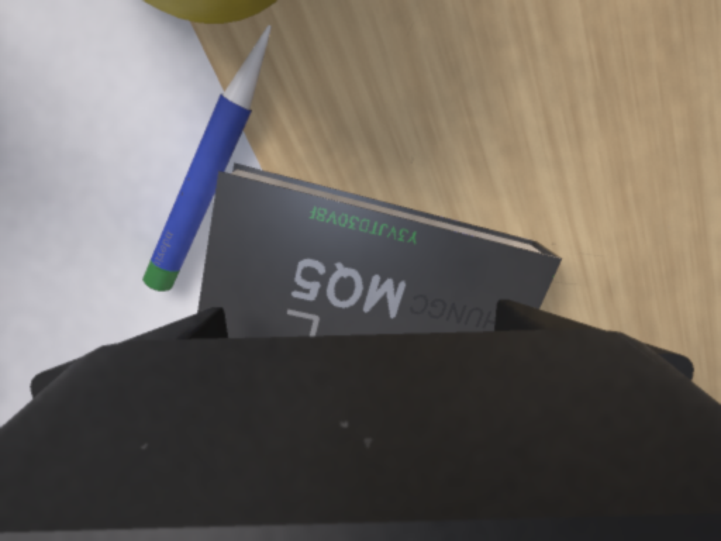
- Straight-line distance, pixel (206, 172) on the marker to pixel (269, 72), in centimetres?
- 4 cm
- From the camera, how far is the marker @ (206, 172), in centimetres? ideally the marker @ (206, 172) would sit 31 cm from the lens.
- 15 cm
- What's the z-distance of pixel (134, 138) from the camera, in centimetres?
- 15 cm
